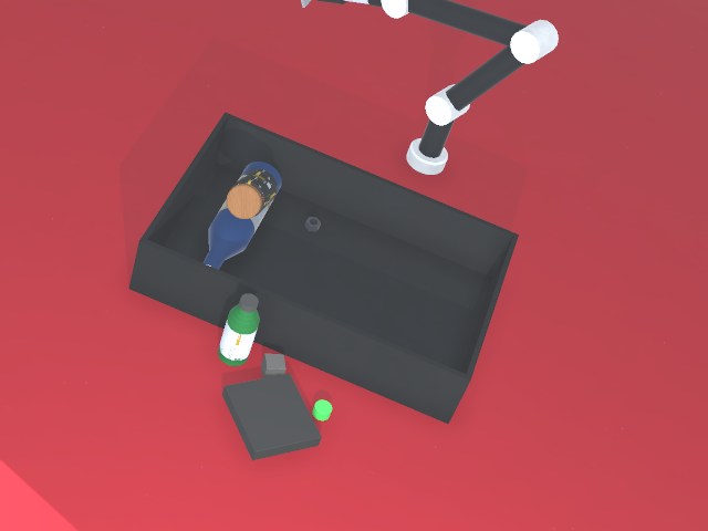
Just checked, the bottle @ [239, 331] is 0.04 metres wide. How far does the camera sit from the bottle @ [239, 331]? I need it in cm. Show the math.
Physical span ≈ 4.0 cm, as given
Endpoints: (226, 325), (254, 334)
Span in the image = sqrt((254 - 226)^2 + (334 - 325)^2) = 29 px
Focal length ≈ 1340 px
Depth = focal length * physical span / span in the image = 1340 * 4.0 / 29 = 184.8 cm
